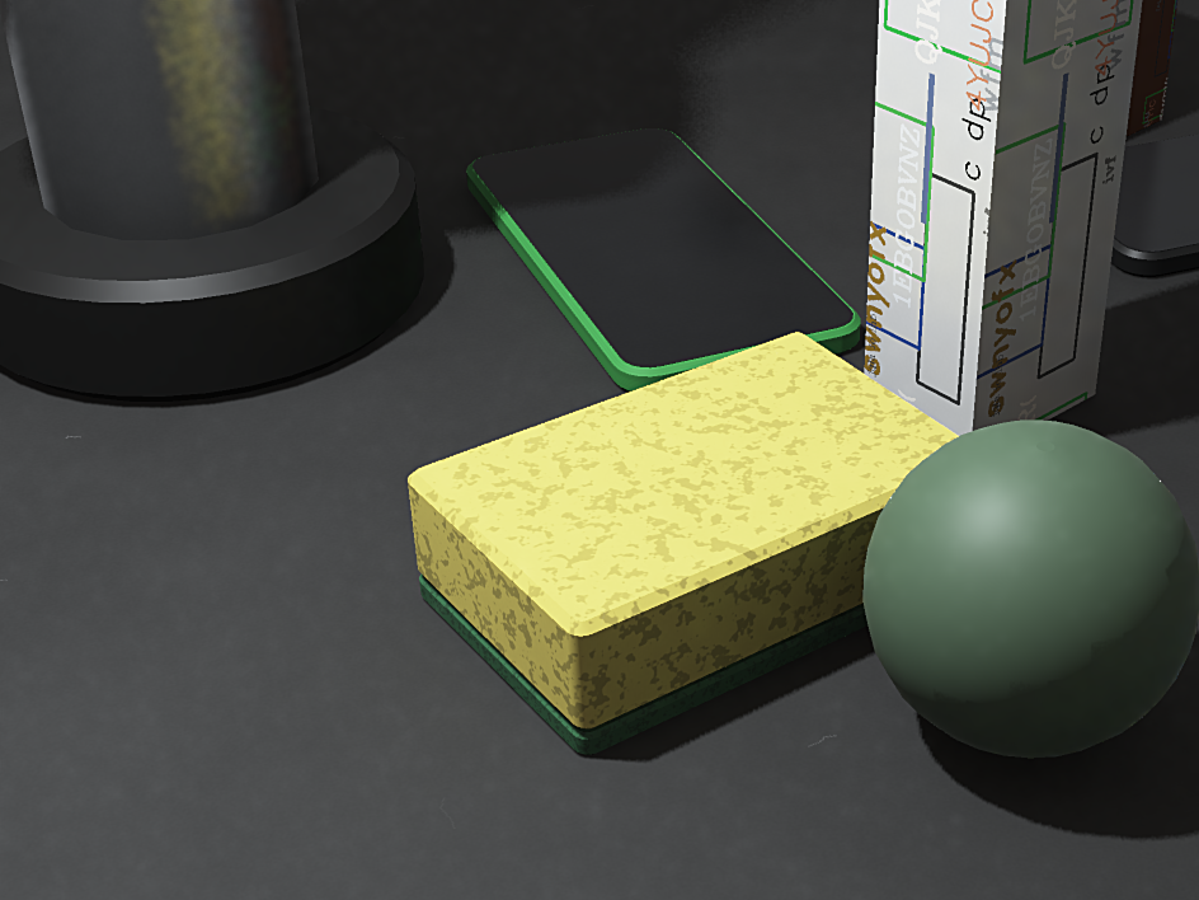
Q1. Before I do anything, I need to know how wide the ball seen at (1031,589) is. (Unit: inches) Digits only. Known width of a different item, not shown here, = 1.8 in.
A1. 2.5

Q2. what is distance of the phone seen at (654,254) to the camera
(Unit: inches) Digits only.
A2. 21.9

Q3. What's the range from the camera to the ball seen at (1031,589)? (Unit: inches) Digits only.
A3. 13.9

